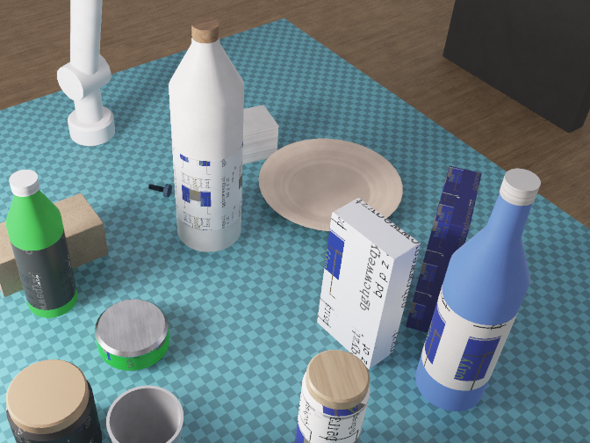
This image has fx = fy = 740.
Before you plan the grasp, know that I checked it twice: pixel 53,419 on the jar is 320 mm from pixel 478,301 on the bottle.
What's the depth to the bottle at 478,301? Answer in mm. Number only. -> 550
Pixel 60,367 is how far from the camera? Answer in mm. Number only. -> 552
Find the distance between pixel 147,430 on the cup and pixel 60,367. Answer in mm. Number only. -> 87
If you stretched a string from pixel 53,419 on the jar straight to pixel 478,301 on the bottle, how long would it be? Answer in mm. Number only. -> 320
